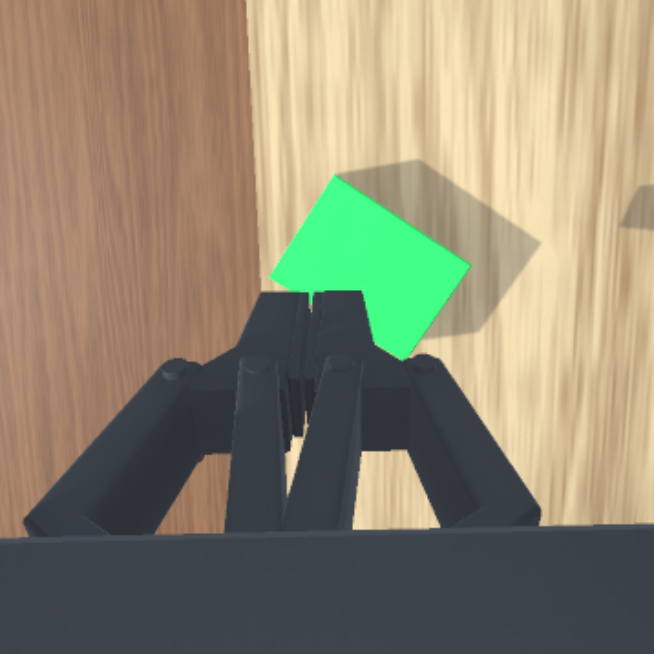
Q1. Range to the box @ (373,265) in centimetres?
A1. 20.6 cm.

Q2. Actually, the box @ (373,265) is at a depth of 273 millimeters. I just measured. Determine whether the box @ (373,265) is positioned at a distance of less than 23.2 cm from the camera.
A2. No.

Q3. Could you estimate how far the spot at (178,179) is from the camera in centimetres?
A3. 29.8 cm.

